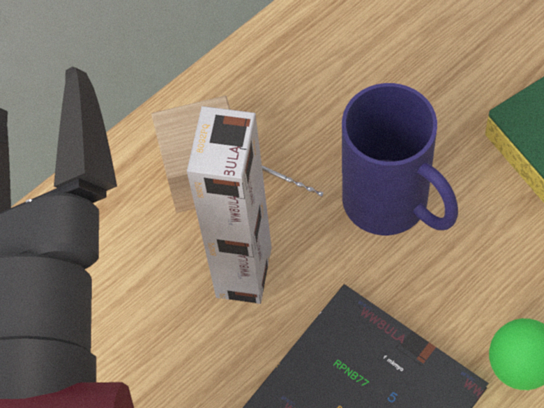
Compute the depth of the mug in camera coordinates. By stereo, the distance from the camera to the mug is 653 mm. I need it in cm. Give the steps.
Distance from the camera = 65.3 cm (your figure)
No estimate is needed, so the answer is 65.3 cm.
